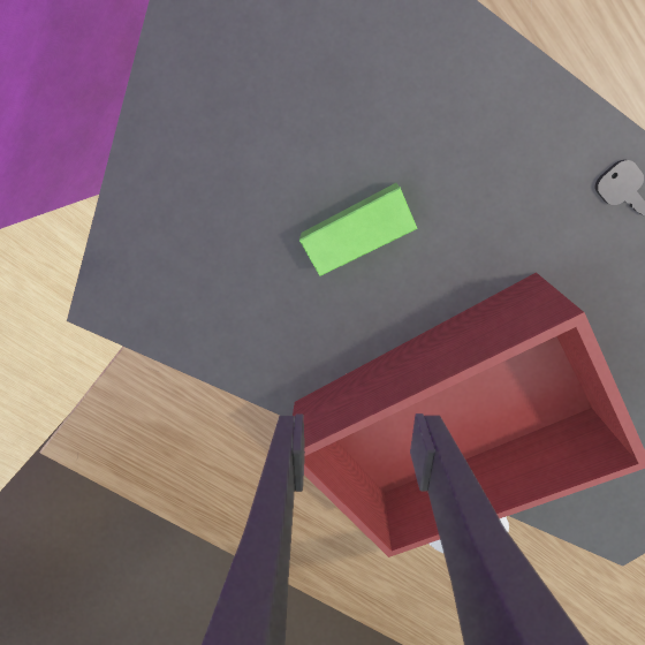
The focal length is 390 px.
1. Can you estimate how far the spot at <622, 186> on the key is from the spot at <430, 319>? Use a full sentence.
The segment joining the spot at <622, 186> on the key and the spot at <430, 319> has a length of 15.5 centimetres.
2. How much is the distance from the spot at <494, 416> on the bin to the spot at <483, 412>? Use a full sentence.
The Euclidean distance from the spot at <494, 416> on the bin to the spot at <483, 412> measures 1.2 centimetres.
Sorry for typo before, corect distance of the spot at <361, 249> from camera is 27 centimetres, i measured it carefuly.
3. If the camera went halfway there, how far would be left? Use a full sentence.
Going by the figure you gave, it's 13.5 centimetres.
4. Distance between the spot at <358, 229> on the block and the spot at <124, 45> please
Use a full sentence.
A string stretched from the spot at <358, 229> on the block to the spot at <124, 45> would measure 50.8 centimetres.
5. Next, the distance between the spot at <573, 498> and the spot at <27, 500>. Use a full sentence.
The Euclidean distance from the spot at <573, 498> to the spot at <27, 500> measures 67.5 centimetres.
